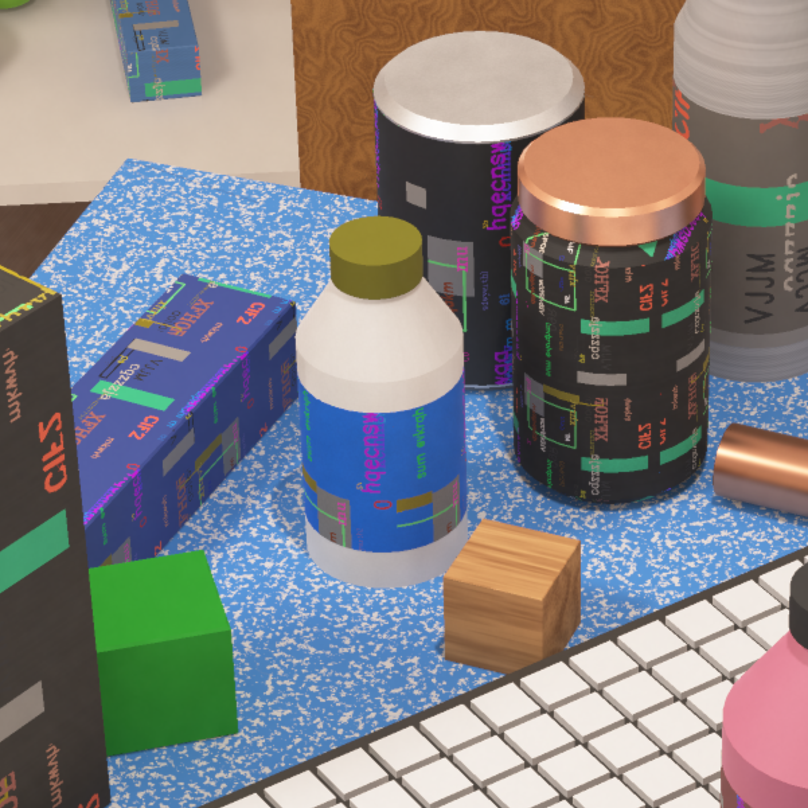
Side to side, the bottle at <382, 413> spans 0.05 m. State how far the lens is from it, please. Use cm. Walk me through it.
Physical size ≈ 5.0 cm, as given
Edges: (299, 405), (464, 399)
Size in pixels = √((464 - 299)² + (405 - 399)²) = 165 px
Focal length ≈ 3910 px
Distance = focal length · physical size / size in pixels = 3910 · 5.0 / 165 = 118.5 cm
